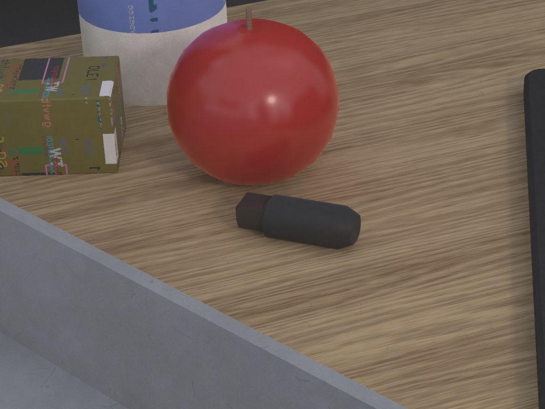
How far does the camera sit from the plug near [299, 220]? 24.8 inches.
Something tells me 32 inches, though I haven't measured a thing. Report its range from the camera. 24.8 inches.
